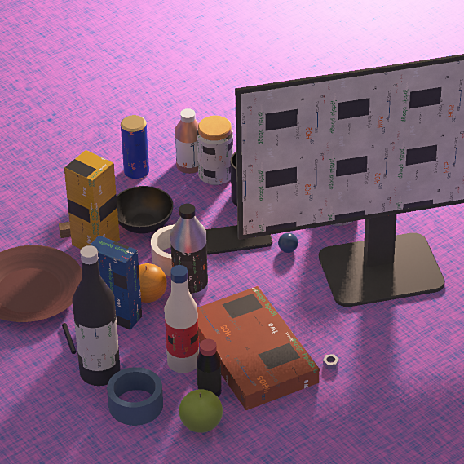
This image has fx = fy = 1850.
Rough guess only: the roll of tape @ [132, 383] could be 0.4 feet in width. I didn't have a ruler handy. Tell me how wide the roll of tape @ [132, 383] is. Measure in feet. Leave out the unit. 0.3
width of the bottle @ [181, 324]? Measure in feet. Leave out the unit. 0.2
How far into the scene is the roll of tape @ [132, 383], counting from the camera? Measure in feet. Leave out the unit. 11.1
